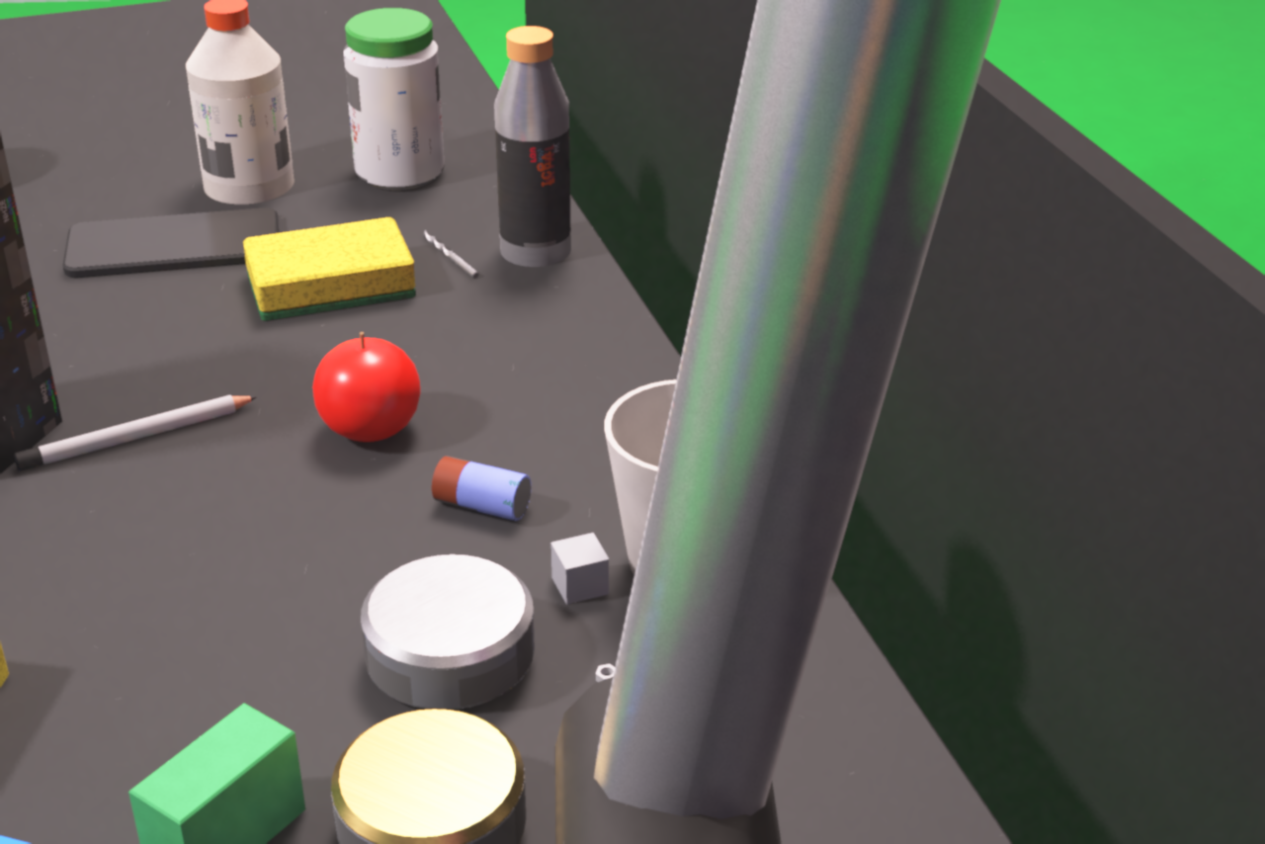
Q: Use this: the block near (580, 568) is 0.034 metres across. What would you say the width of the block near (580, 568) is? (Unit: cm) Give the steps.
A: Actual size ≈ 3.4 cm (from the question)
No estimate is needed, so the answer is 3.4 cm.
